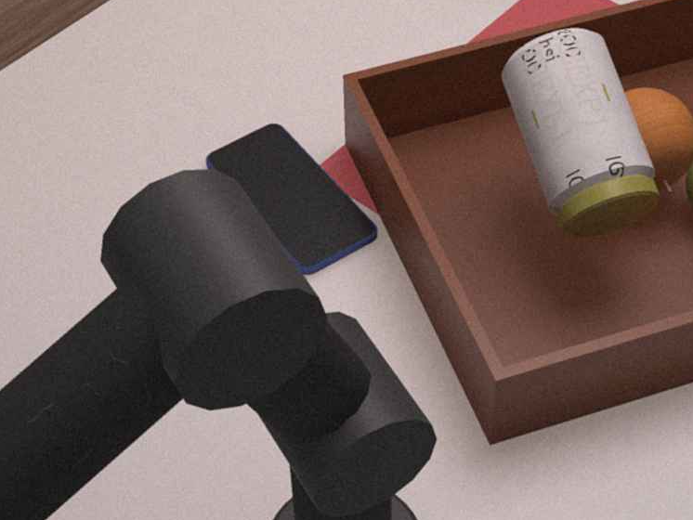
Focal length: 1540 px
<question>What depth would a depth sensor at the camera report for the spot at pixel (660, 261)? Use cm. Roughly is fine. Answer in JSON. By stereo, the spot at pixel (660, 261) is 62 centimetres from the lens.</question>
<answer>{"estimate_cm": 62}</answer>
